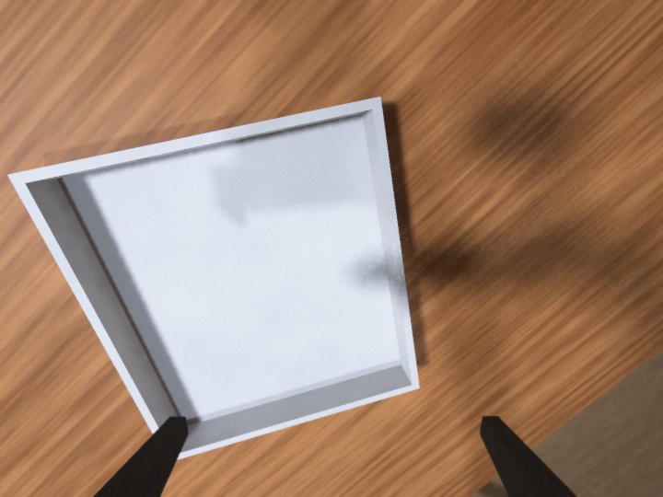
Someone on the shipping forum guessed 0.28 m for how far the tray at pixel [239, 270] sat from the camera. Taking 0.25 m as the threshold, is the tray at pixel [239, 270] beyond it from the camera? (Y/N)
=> N
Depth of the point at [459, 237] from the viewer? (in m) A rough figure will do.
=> About 0.23 m.
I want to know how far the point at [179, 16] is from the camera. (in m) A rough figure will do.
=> Its depth is about 0.16 m.
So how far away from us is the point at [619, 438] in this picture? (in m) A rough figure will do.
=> Somewhere near 1.61 m.
